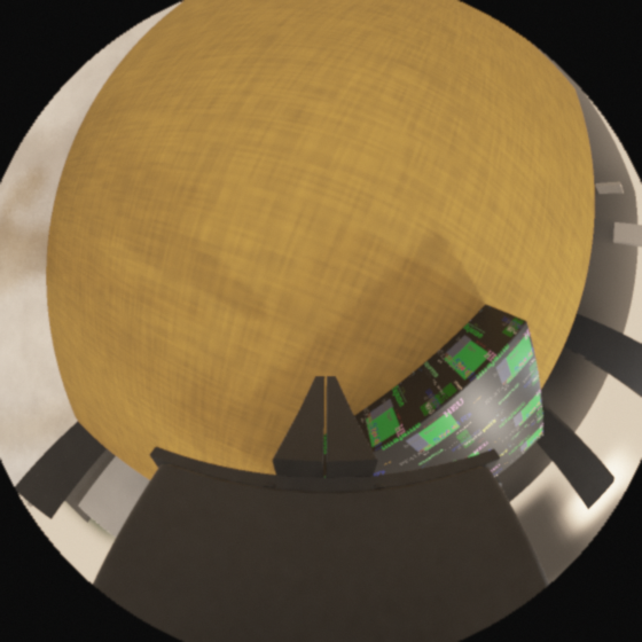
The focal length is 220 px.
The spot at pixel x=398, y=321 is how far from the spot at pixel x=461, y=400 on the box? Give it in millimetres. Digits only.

75

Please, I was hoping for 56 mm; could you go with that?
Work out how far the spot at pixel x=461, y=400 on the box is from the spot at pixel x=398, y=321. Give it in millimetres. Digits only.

75

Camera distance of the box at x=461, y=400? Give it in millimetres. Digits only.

117

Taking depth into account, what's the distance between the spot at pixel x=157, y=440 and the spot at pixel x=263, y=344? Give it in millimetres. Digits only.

249

